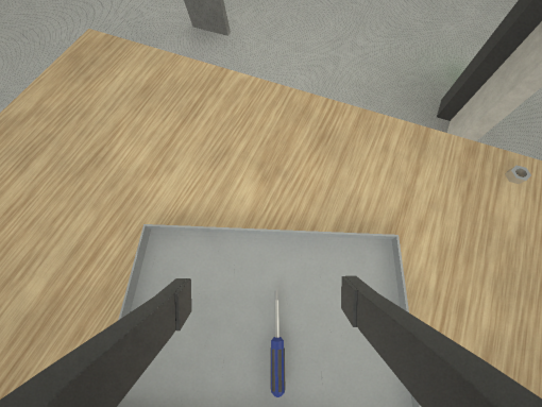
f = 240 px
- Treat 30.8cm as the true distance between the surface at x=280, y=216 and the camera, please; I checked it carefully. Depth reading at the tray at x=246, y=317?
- Around 26.4cm
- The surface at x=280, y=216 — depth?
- 30.8cm
